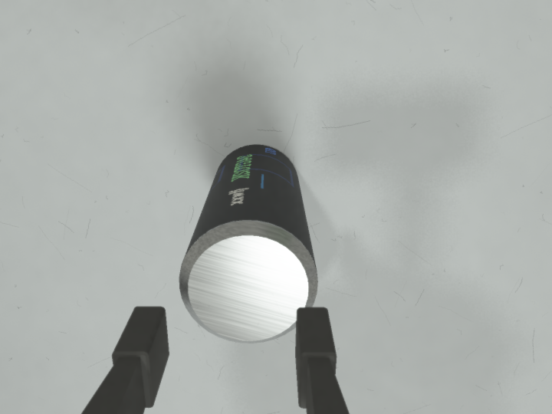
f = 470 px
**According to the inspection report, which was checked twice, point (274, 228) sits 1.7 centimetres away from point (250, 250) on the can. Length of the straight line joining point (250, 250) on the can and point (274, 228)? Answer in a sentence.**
It's 1.7 centimetres, as stated.

